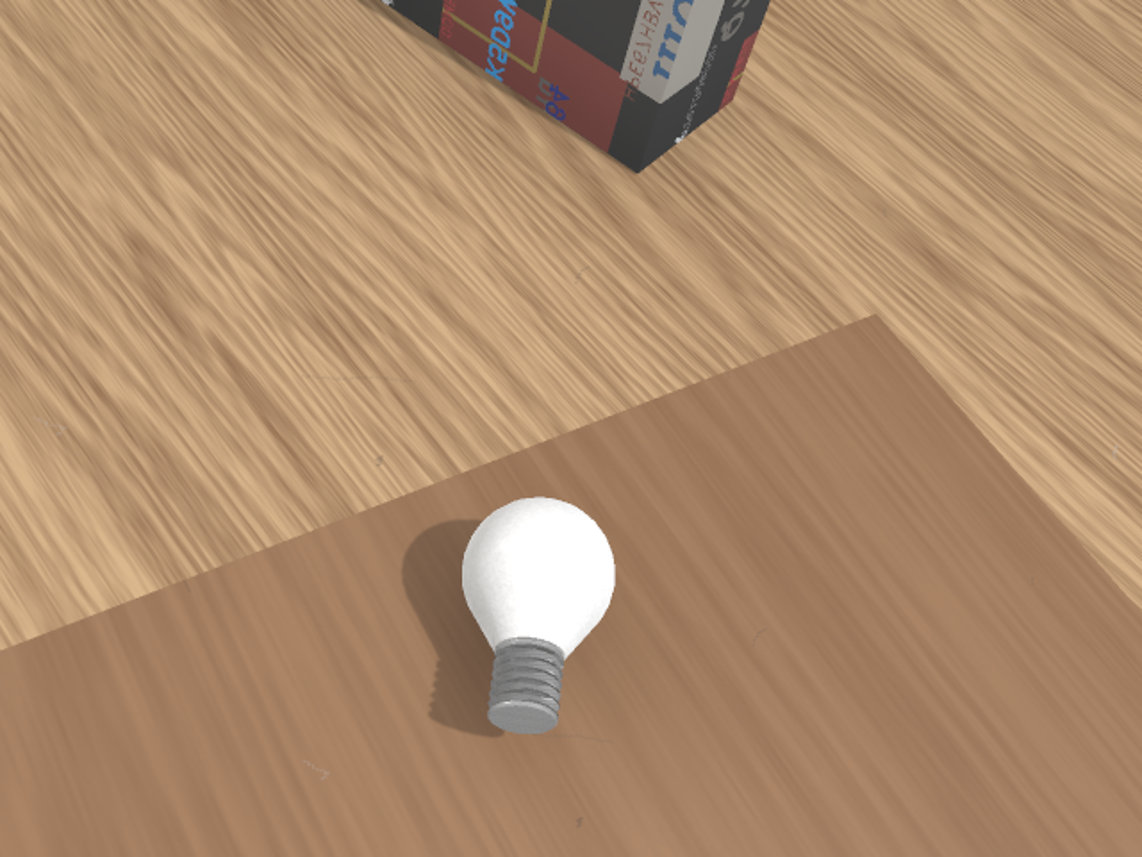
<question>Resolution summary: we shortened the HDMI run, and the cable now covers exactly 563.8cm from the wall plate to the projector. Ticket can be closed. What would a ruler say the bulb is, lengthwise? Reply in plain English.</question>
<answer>The overall length of the bulb works out to 4.6cm.</answer>
